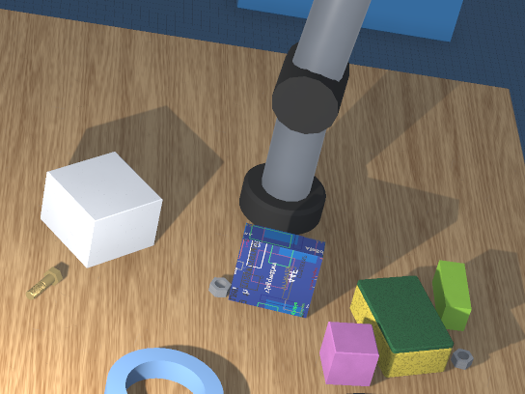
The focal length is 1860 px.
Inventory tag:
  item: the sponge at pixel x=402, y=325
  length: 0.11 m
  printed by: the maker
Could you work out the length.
0.11 m
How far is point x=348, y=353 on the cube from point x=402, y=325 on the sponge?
0.08 m
